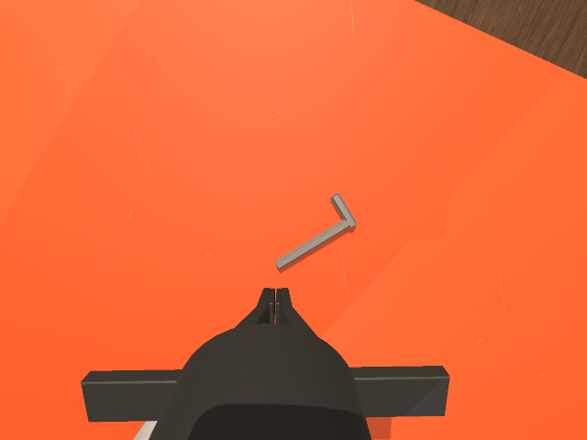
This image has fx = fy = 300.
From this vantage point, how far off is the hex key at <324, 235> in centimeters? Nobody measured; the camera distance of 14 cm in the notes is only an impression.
16.9 cm

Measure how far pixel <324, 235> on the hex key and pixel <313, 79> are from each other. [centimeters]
8.4 cm

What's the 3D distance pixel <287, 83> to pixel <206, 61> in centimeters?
4.3 cm

